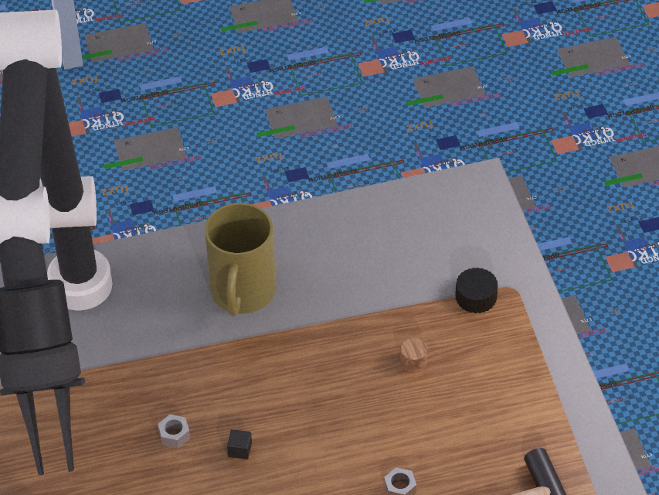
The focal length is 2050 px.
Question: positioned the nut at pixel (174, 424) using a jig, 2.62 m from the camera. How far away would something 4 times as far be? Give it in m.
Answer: 10.48 m

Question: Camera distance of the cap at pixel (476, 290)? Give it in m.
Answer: 2.73 m

